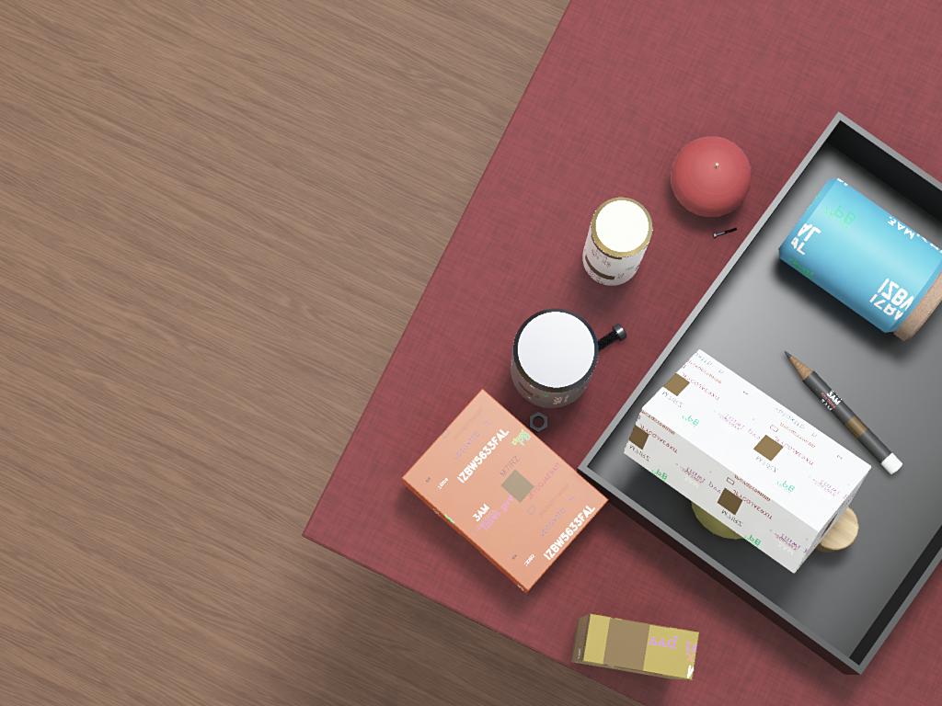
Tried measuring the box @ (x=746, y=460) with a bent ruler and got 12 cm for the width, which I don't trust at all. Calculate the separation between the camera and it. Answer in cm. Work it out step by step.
True size ≈ 11.1 cm
Edges: (706, 511), (781, 405)
Apparent size = √((781 − 706)² + (511 − 405)²) = 130 px
Focal length ≈ 1930 px
Depth = focal length × true size ÷ apparent size = 1930 × 11.1 ÷ 130 = 164.8 cm
